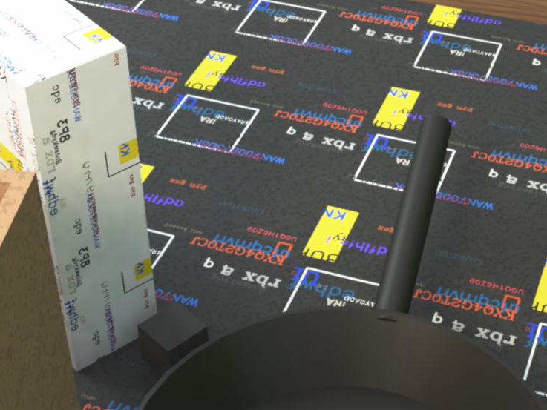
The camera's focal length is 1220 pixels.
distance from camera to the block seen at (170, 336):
0.741 meters
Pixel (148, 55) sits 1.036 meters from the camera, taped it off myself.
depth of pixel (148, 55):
1.036 meters
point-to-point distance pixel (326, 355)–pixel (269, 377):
0.036 meters
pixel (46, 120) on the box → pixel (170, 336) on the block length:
0.166 meters
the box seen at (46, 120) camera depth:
0.646 meters
